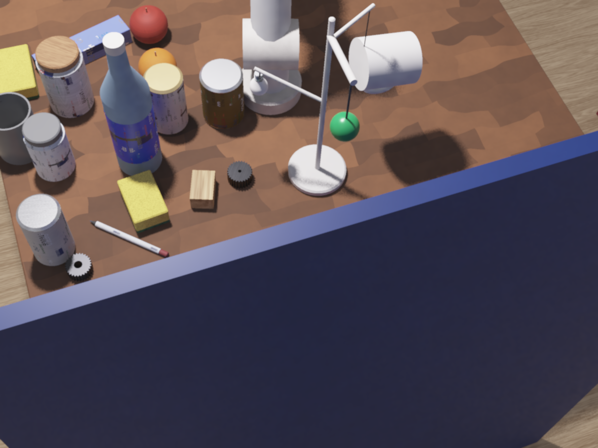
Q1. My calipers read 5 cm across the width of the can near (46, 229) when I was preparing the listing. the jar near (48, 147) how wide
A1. about 5 cm

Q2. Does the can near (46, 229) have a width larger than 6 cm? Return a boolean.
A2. false

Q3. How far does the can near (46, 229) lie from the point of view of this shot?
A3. about 98 cm

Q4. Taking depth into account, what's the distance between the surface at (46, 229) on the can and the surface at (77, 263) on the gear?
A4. about 8 cm

